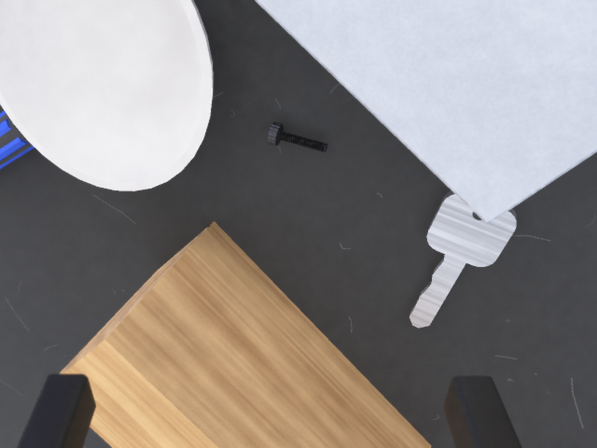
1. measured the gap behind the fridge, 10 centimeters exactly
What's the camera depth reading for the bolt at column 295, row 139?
about 16 centimeters
